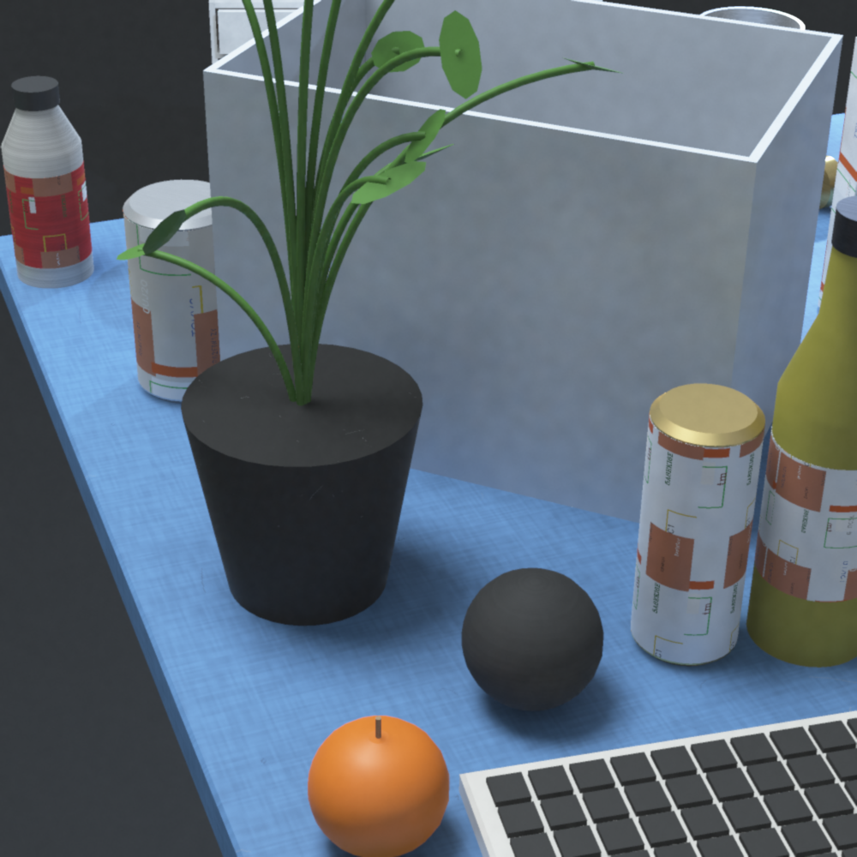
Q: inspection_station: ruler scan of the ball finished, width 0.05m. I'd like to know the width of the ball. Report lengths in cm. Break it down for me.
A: True size = 5.0 cm, as given
Answer: 5.0 cm
